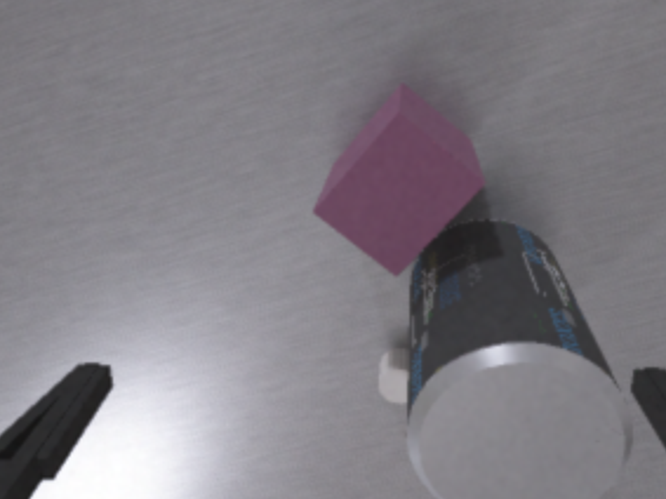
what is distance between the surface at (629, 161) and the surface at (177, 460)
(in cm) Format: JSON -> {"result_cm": 29.6}
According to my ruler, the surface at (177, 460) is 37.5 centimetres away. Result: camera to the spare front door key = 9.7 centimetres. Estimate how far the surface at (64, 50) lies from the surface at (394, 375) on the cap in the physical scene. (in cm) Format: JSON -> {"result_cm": 22}
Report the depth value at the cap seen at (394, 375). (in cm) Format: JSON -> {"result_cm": 30.9}
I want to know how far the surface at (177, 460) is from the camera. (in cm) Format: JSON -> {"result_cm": 37.5}
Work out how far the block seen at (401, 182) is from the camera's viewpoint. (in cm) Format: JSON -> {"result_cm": 21.8}
